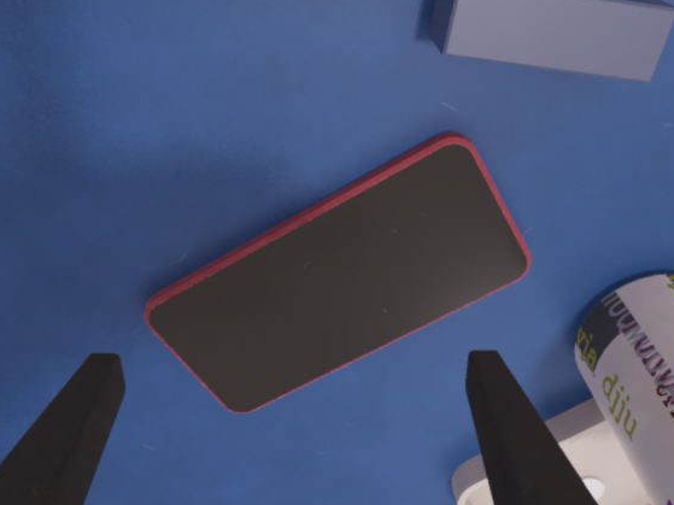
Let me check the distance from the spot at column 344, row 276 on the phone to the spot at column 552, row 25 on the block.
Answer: 0.119 m.
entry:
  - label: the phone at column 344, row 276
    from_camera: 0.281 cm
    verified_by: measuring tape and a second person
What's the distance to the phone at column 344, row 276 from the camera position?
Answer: 0.281 cm can't be right. It looks like about 0.281 m.
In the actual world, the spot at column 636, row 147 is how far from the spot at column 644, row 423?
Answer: 0.102 m.
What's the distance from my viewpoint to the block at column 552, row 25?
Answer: 0.217 m.
